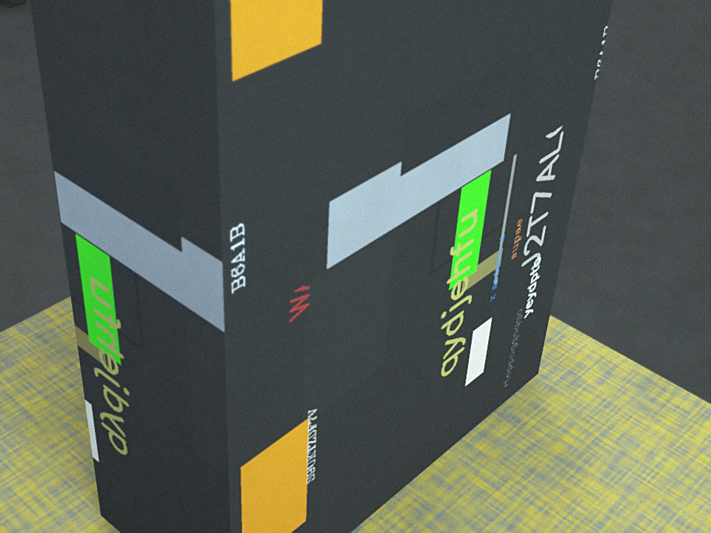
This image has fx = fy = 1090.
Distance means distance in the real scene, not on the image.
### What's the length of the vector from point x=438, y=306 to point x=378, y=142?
7.4 cm

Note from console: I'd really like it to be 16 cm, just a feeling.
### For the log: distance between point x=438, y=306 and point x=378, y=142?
7.4 cm

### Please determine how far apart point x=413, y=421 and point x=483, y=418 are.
5 cm

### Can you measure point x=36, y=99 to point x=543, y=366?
204.9 cm

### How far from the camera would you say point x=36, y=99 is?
227.5 cm

